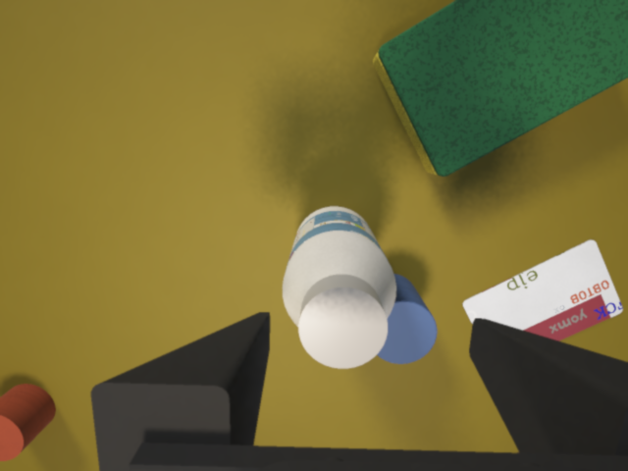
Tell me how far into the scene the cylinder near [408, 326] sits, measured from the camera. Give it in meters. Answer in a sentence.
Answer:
The z-distance from the camera to the cylinder near [408, 326] is 0.199 m.
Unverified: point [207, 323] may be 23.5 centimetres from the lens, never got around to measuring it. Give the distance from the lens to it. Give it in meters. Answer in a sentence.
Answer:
The z-distance from the camera to point [207, 323] is 0.249 m.
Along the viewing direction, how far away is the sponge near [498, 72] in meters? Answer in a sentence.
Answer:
Along the camera's viewing axis, the sponge near [498, 72] is 0.184 m out.
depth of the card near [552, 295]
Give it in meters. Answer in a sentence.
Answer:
The distance between the lens and the card near [552, 295] is 0.238 m.
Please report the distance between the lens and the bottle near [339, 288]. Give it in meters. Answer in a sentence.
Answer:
The camera depth at the bottle near [339, 288] is 0.125 m.
